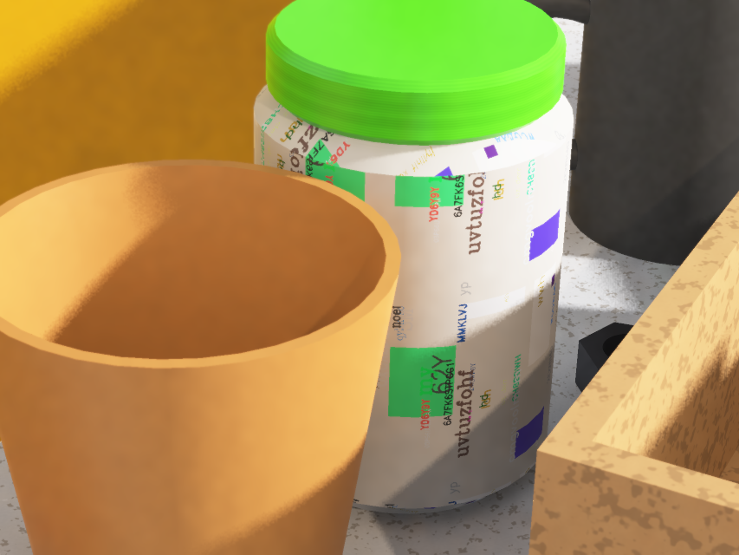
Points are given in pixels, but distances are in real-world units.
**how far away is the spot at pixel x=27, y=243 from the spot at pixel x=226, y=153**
1063mm

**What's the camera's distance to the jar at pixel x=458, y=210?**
380mm

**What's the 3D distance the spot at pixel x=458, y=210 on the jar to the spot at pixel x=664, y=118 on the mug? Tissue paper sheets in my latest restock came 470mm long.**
158mm

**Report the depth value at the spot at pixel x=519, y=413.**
418mm

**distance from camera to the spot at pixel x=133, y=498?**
330mm

